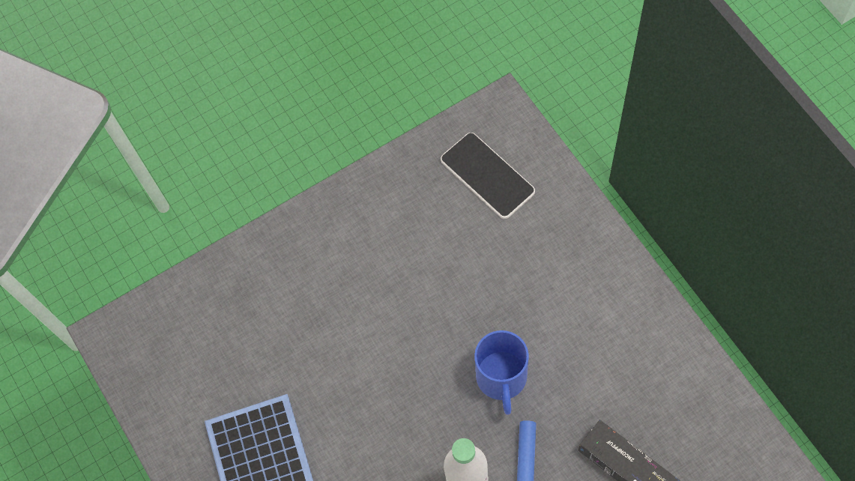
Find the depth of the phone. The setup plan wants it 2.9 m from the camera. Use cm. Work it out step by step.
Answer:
Real size ≈ 15.4 cm
Edges: (455, 145), (521, 206)
Apparent size = √((521 − 455)² + (206 − 145)²) = 90 px
Focal length ≈ 1130 px
Distance from the camera = focal length × real size / apparent size = 1130 × 15.4 / 90 = 193.4 cm
